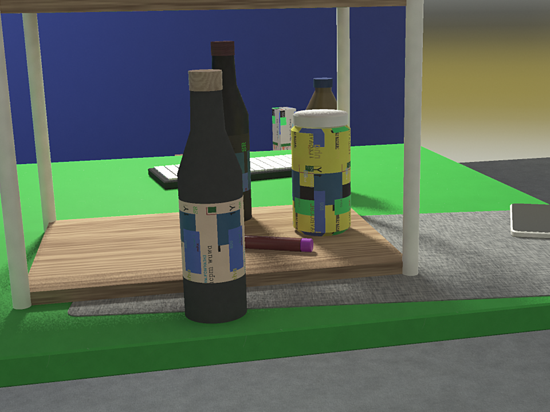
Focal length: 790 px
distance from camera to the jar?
~0.939 meters
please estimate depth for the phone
~1.032 meters
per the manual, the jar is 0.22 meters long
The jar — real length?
0.22 meters
